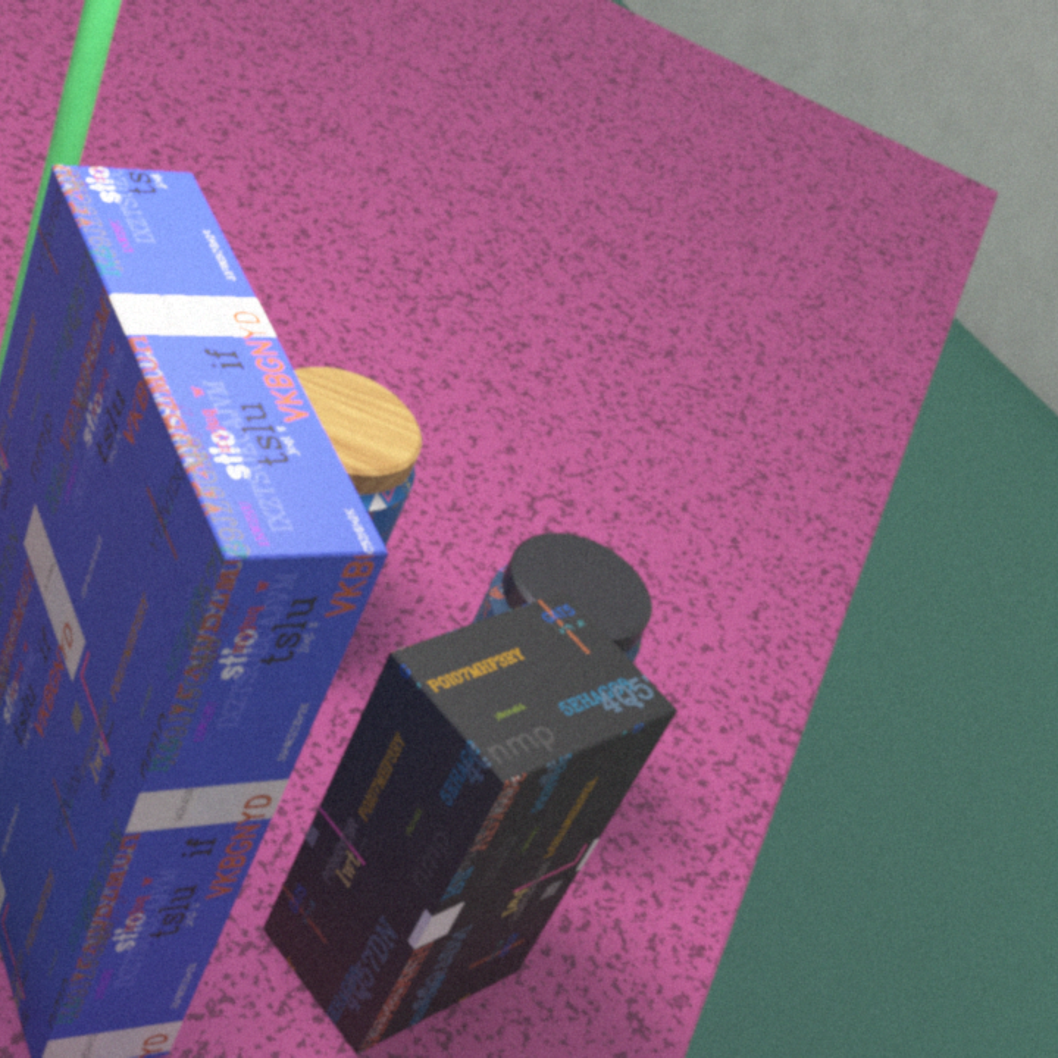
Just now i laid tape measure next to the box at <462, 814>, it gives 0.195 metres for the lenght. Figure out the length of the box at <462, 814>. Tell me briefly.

It's 0.195 metres long.

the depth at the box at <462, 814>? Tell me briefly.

The camera is 0.696 metres from the box at <462, 814>.

